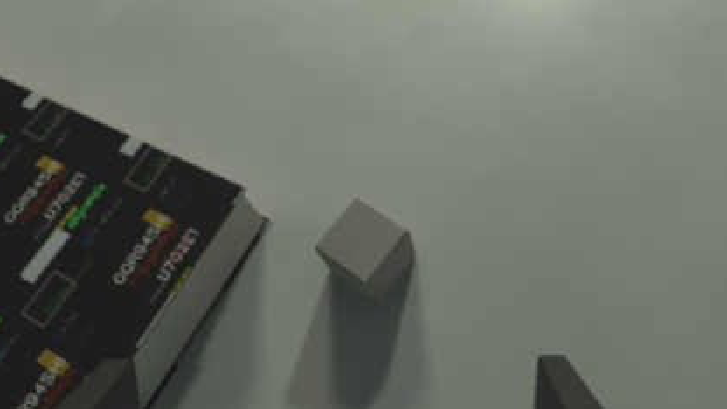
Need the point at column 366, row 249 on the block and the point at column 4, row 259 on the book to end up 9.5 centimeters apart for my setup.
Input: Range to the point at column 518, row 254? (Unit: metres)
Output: 0.22 meters
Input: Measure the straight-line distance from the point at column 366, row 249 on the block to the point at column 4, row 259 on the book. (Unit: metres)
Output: 0.129 meters
